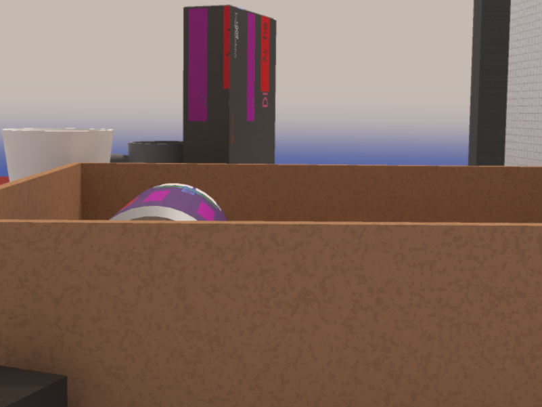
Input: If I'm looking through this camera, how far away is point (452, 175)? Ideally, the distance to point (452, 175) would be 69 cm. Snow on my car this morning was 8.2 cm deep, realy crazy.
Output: 56 cm
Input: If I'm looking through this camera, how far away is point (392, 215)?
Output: 56.2 cm
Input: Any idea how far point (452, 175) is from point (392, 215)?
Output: 5 cm
